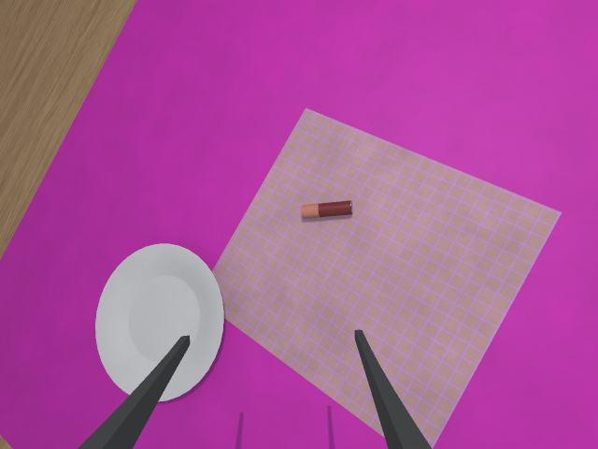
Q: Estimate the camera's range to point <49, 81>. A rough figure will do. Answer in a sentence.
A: In camera coordinates, point <49, 81> has a depth of 1.82 m.
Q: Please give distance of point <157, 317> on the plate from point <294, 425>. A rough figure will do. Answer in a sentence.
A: The distance from point <157, 317> on the plate to point <294, 425> is 0.24 m.
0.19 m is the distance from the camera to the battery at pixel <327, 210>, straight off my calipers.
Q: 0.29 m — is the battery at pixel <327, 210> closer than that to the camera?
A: yes
